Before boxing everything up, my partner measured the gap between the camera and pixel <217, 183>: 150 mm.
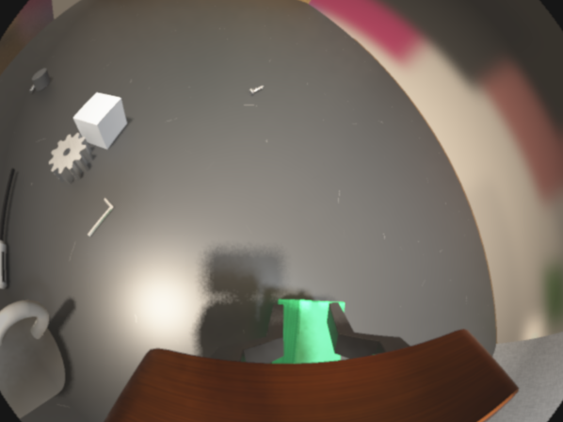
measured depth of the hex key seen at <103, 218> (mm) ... 105
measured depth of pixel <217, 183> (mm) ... 150
